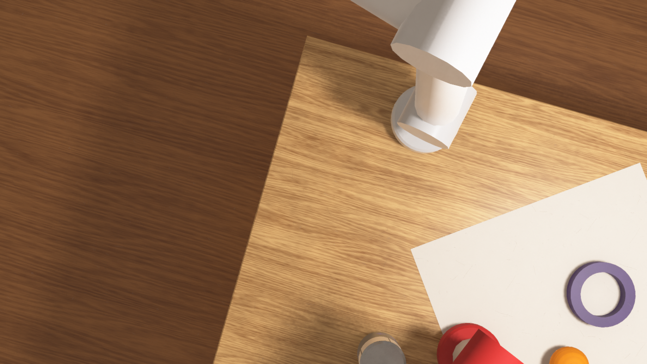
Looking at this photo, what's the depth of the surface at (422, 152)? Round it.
1.4 m
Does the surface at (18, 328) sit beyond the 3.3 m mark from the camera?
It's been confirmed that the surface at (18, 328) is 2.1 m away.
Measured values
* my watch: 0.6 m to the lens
no
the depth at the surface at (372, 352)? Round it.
1.3 m
